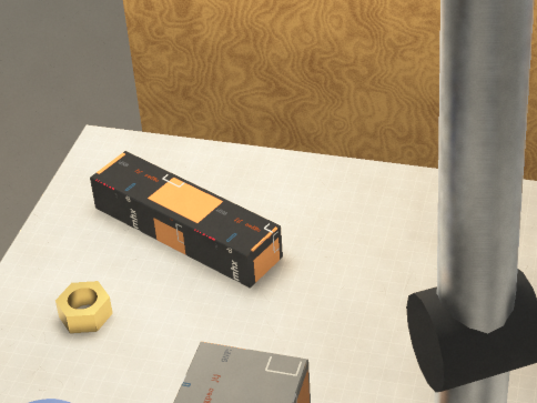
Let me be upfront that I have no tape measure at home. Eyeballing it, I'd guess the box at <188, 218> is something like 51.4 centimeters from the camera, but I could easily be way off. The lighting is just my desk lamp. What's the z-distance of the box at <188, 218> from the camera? Looks like 106.9 centimeters.
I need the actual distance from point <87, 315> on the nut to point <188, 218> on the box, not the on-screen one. I get 12.1 centimeters.
